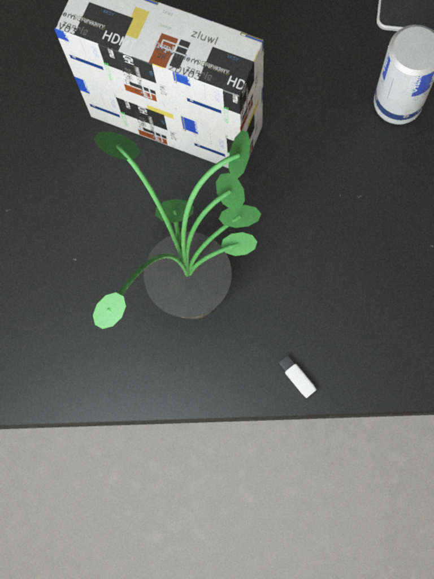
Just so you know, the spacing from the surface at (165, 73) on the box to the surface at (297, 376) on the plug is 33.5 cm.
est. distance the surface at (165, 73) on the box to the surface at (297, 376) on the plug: 33.5 cm
